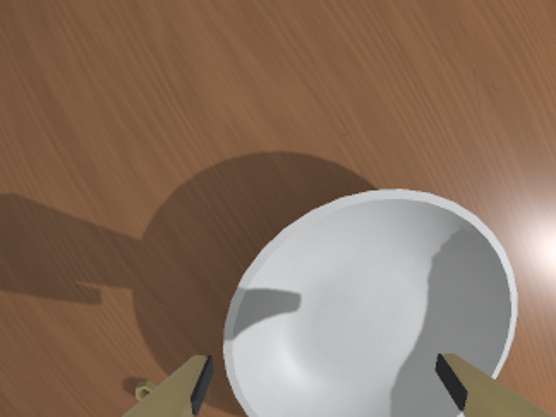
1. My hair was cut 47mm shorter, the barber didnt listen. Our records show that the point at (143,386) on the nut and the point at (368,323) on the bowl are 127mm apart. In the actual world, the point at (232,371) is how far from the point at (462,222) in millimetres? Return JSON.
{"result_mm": 119}
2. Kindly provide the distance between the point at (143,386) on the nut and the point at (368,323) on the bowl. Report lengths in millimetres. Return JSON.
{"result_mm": 127}
